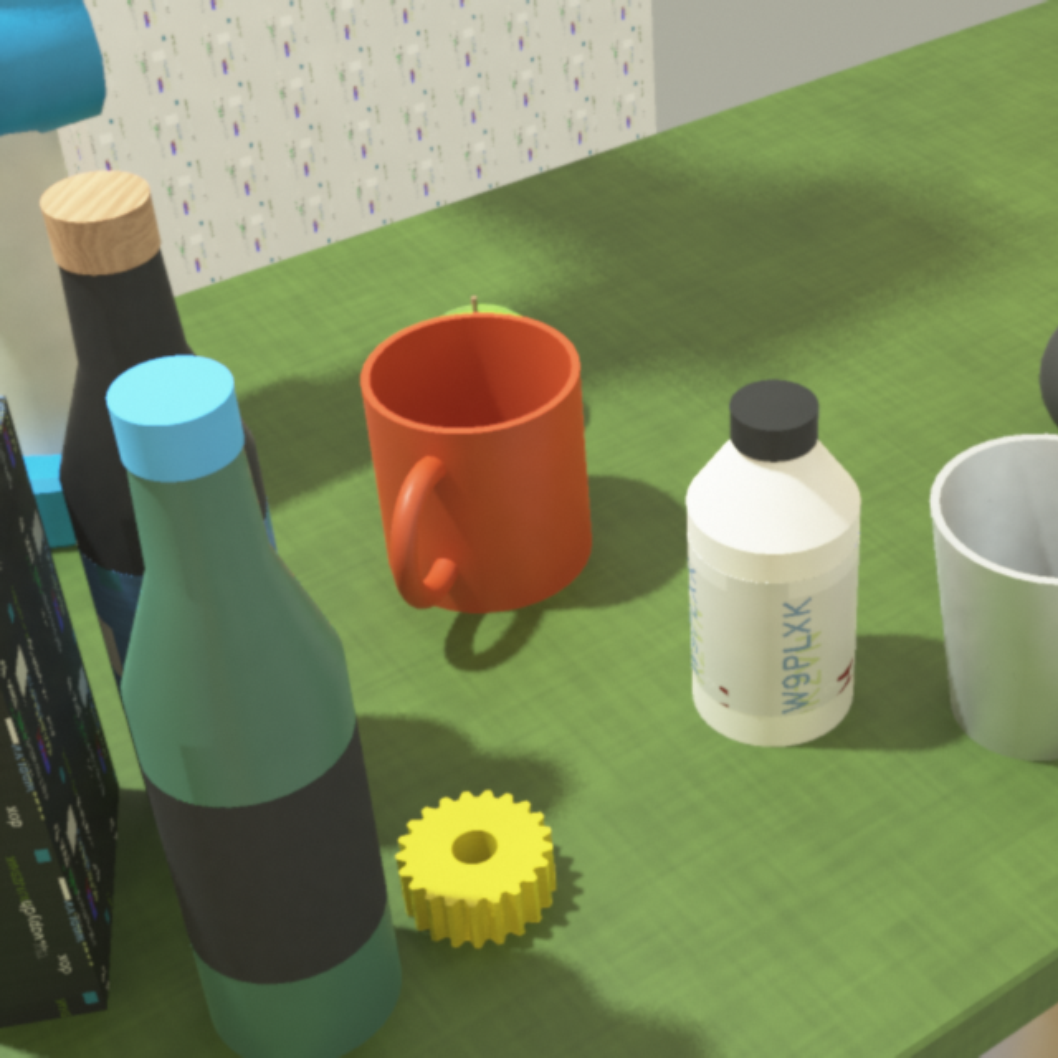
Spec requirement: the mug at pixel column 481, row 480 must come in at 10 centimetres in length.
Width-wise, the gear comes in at 5 centimetres.
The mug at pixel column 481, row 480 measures 7.9 centimetres across.
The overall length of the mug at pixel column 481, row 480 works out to 11.9 centimetres.
